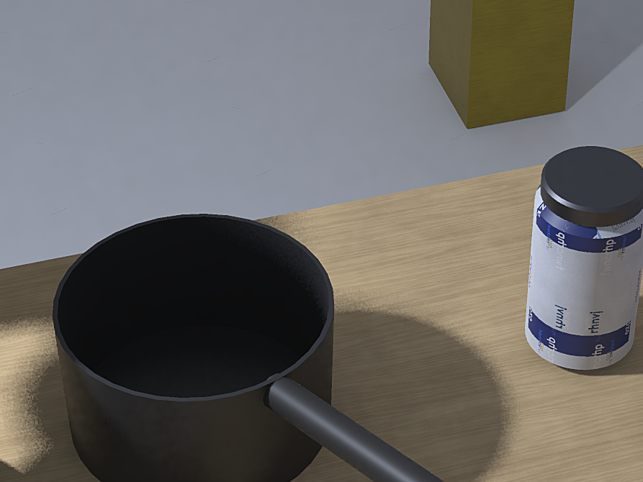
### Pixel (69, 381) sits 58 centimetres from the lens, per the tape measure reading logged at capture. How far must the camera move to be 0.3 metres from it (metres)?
That comes to 0.28 metres.

